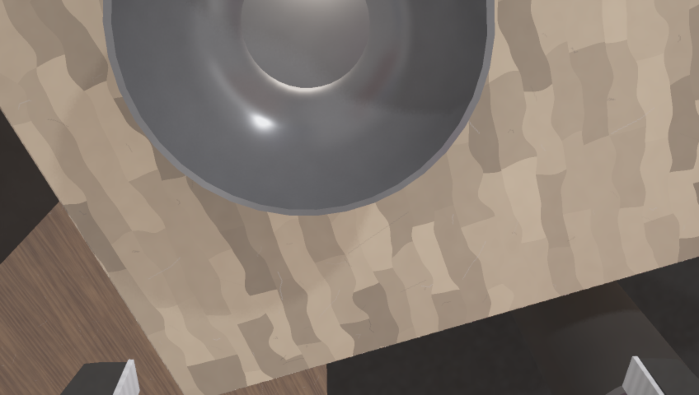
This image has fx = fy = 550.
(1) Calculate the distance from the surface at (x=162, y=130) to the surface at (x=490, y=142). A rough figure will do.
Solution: 6 inches.
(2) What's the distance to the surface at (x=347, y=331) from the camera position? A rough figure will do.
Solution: 13 inches.
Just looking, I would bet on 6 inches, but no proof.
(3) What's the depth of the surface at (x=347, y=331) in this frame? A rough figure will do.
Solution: 13 inches.
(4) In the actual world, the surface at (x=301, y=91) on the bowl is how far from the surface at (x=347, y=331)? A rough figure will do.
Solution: 6 inches.
